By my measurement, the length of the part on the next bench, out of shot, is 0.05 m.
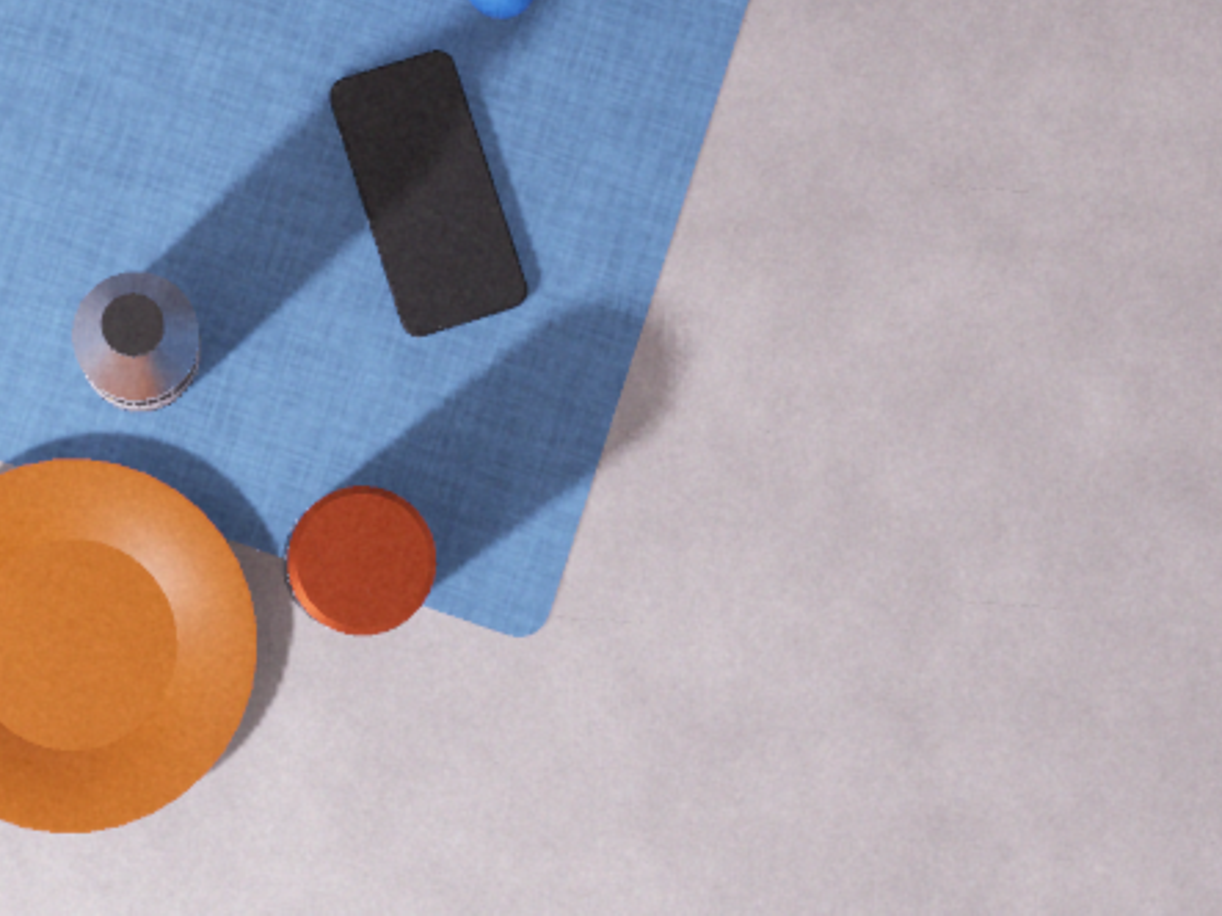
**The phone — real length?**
0.15 m

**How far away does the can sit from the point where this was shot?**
1.3 m

